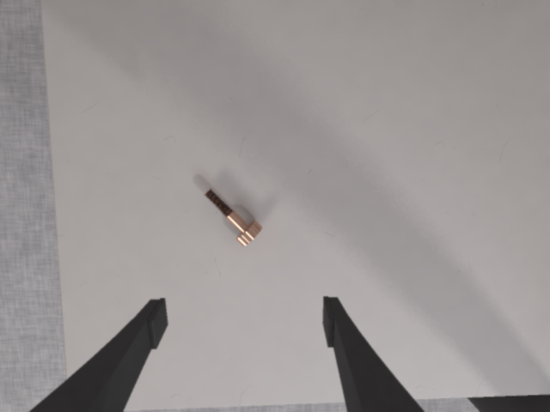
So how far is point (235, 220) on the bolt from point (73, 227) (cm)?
14.2

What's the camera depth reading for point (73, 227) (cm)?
31

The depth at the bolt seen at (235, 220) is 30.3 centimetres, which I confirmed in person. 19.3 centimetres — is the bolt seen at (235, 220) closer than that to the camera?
Nope.

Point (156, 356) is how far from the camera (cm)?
33.2

